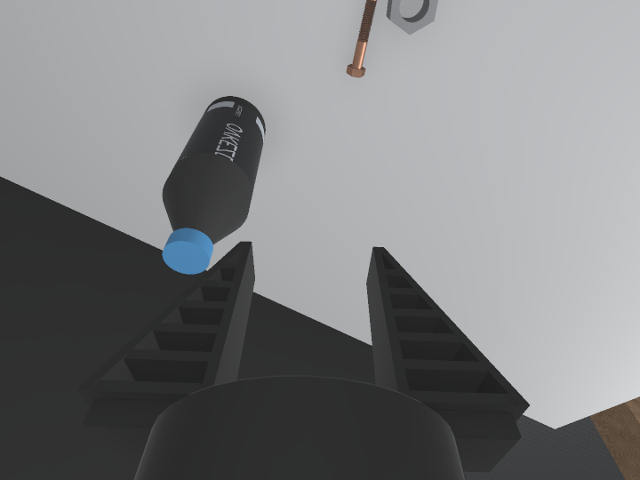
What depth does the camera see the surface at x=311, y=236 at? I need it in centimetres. 50.2 centimetres
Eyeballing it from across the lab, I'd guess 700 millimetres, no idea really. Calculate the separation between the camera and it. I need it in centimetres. 50.2 centimetres
